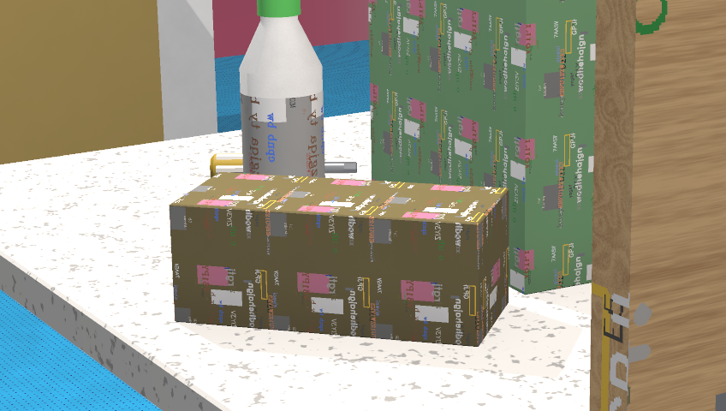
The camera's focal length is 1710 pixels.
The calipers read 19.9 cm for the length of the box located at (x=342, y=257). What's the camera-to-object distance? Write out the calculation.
Physical size = 19.9 cm (from the question)
Opposite edges: (171, 249), (507, 268)
Apparent size = √((507 - 171)² + (268 - 249)²) = 337 px
Depth = focal length × physical size / apparent size = 1710 × 19.9 / 337 = 101.0 cm
